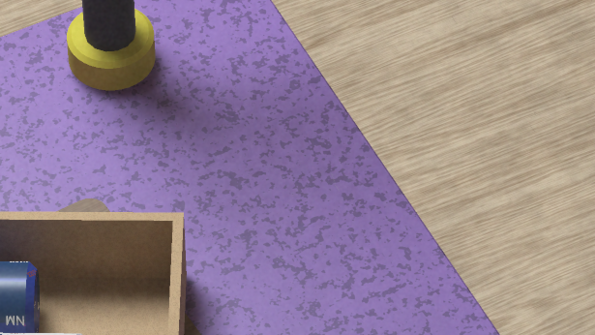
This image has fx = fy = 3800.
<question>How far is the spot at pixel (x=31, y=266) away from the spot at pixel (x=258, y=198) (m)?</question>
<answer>0.22</answer>
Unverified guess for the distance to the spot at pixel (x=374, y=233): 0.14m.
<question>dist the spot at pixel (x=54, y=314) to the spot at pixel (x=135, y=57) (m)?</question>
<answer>0.25</answer>
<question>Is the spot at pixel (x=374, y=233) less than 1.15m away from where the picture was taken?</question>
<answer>no</answer>
